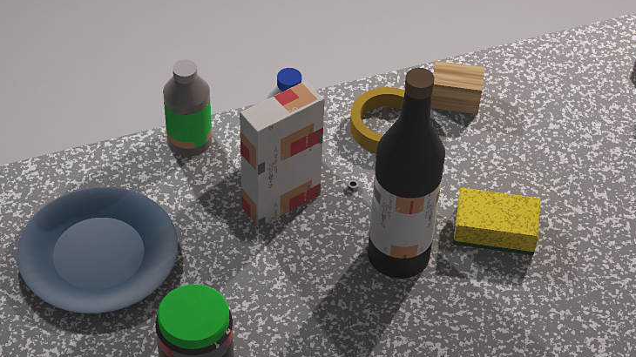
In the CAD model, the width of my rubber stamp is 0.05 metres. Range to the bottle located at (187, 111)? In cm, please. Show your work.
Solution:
True size ≈ 5.7 cm
Edge pixels: (165, 109), (210, 106)
Size in pixels = √((210 - 165)² + (109 - 106)²) = 45 px
Focal length ≈ 1330 px
Depth = focal length × true size / size in pixels = 1330 × 5.7 / 45 = 168.5 cm
